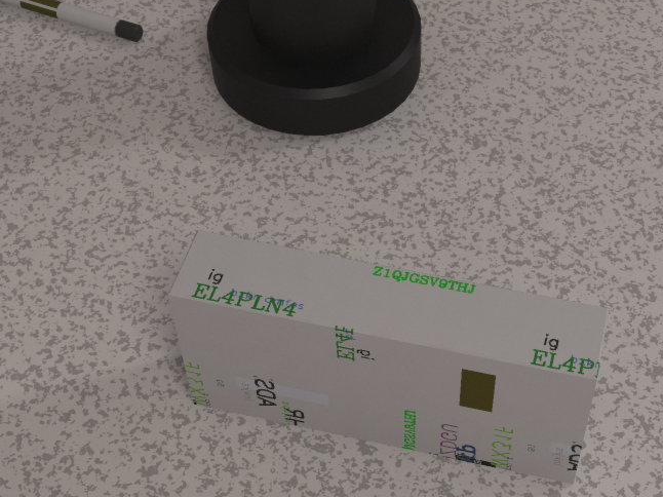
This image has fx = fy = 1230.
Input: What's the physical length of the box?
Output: 0.181 m
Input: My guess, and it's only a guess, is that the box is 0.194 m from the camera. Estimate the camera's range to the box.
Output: 0.509 m
